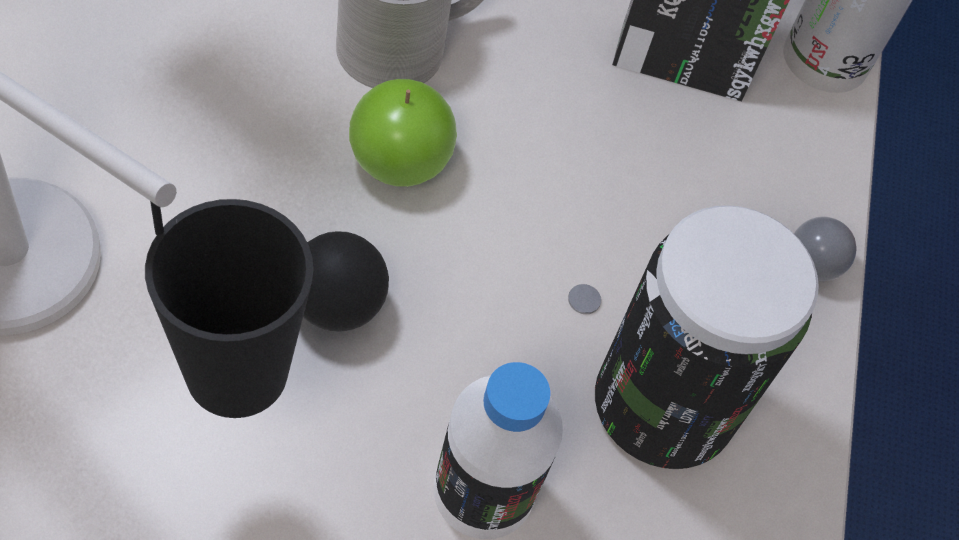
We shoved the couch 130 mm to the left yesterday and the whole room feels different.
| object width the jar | 81 mm |
